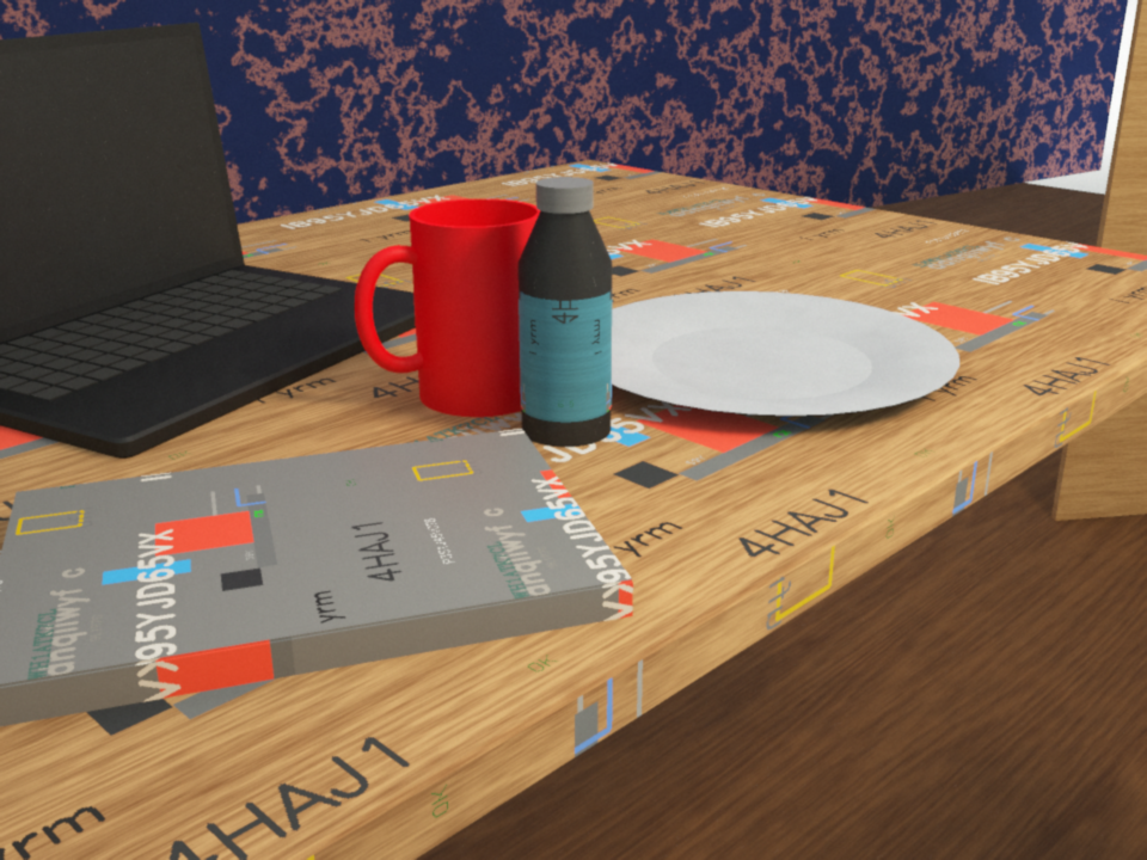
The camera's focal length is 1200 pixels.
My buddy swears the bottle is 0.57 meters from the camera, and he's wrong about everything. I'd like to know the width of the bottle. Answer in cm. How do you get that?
Distance from the camera ~ 64.0 cm
Endpoints: (519, 312), (611, 312)
Size in the image = 611 - 519 = 92 px
Physical size = distance from the camera * size in the image / focal length = 64.0 * 92 / 1200 = 4.9 cm
